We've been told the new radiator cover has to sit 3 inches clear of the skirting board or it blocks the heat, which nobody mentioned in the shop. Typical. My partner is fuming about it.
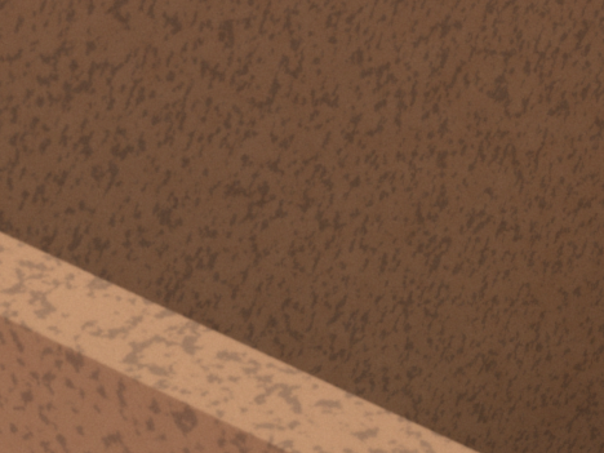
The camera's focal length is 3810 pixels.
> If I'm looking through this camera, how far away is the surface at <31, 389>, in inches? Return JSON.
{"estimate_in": 17.8}
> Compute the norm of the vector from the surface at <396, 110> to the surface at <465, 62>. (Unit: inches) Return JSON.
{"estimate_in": 0.8}
